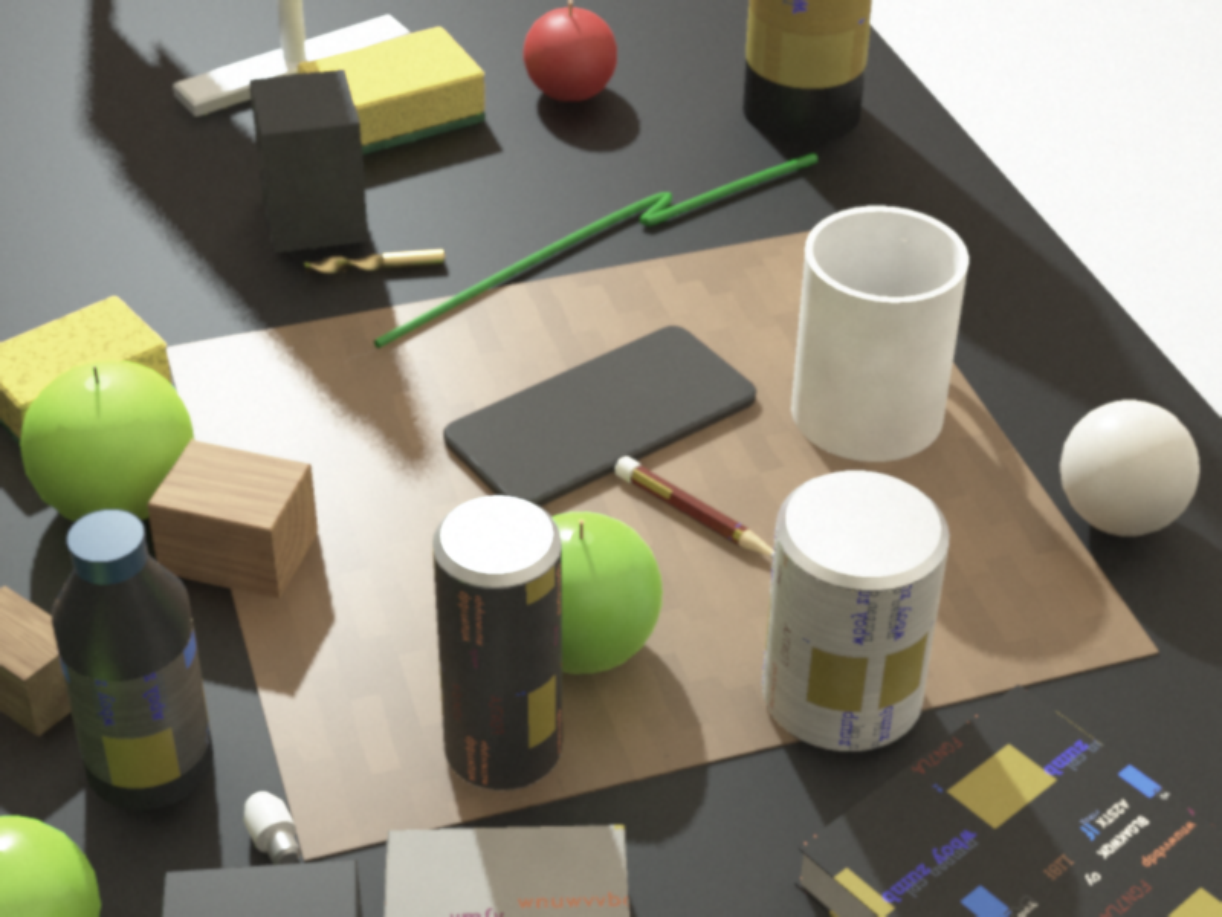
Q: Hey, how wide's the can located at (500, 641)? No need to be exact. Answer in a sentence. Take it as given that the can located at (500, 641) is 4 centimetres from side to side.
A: The physical width of the can located at (500, 641) comes out to 4 centimetres.
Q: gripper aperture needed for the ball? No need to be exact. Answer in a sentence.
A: In reality, the ball is 5 centimetres wide.
